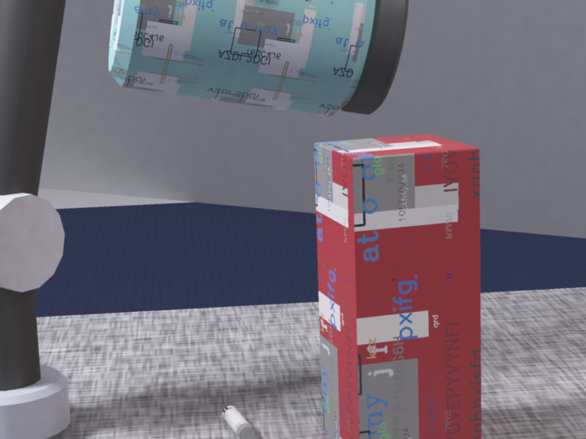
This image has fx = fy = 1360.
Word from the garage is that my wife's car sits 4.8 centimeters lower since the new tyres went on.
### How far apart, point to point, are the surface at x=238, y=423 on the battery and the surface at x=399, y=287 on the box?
15 centimeters

